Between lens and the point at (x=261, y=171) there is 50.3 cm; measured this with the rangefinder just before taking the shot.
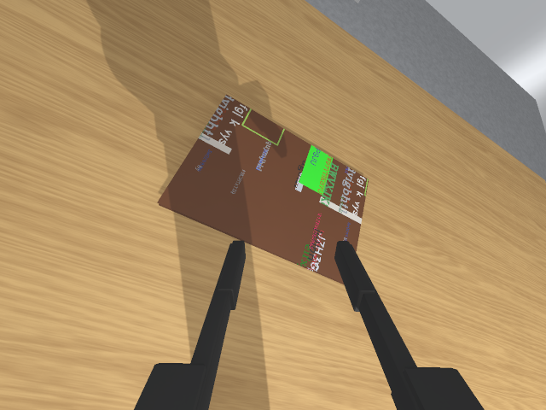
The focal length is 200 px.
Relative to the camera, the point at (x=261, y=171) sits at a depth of 50.3 cm.
